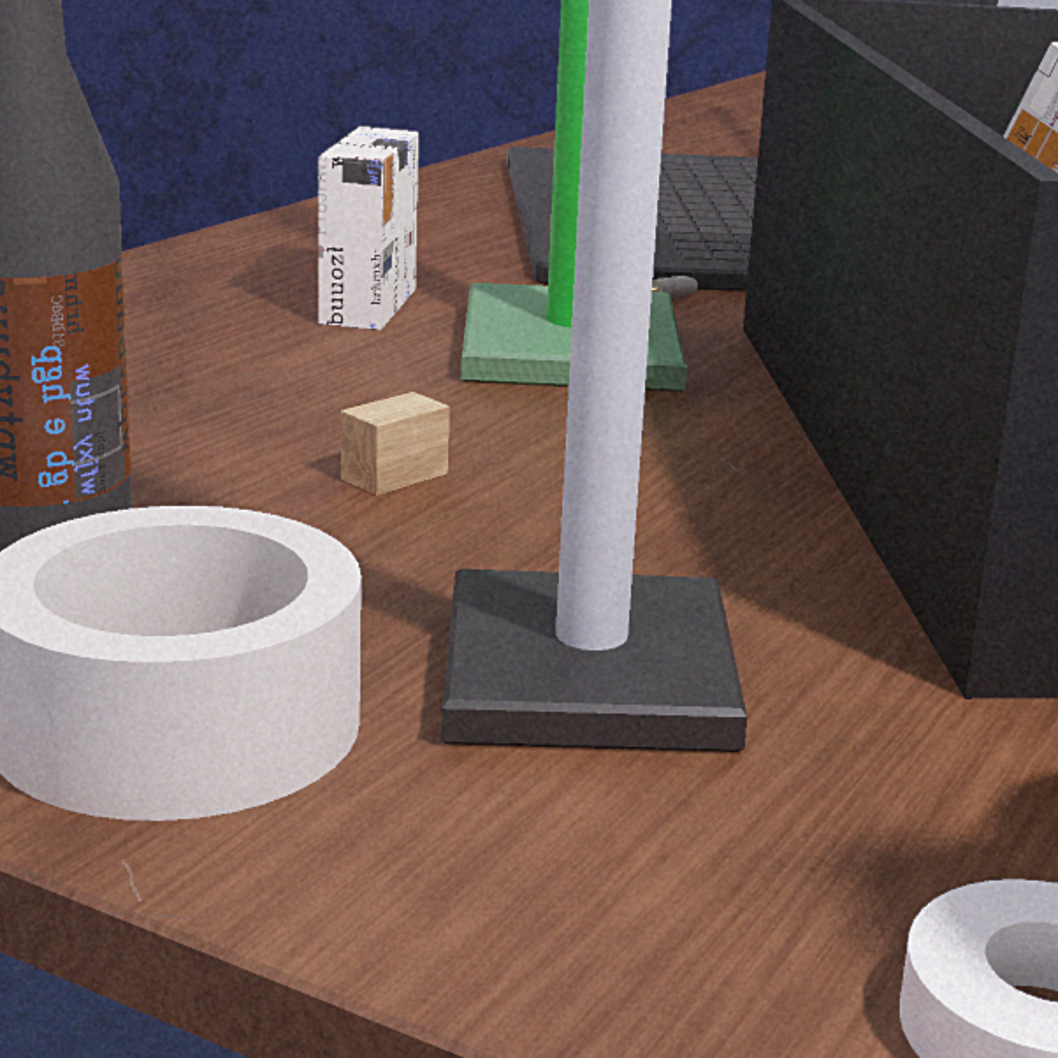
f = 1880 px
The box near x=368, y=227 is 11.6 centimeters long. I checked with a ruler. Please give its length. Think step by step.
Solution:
Physical size = 11.6 cm (given)
So the length is 11.6 cm.
